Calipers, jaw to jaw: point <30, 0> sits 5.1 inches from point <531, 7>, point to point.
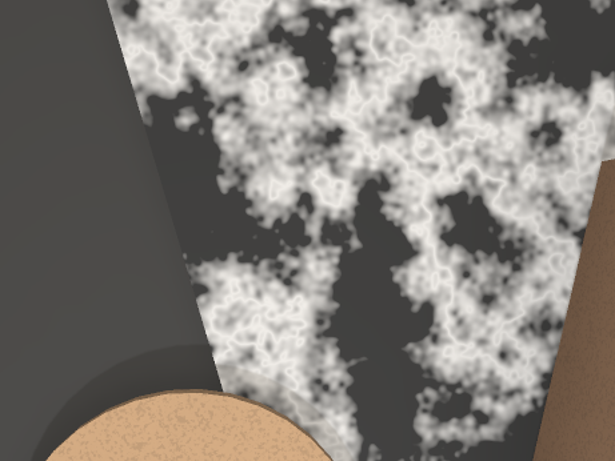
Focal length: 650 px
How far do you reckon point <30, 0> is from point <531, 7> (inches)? 5.1 inches
